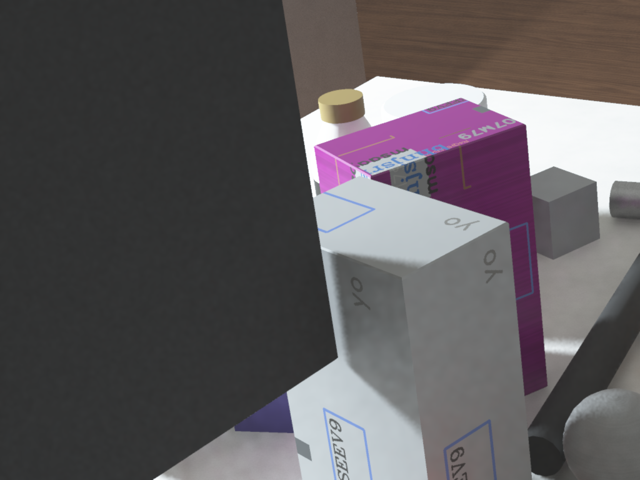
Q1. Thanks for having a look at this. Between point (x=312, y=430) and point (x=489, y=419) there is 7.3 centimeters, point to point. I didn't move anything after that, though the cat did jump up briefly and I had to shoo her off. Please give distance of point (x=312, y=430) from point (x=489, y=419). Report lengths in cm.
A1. 7.3

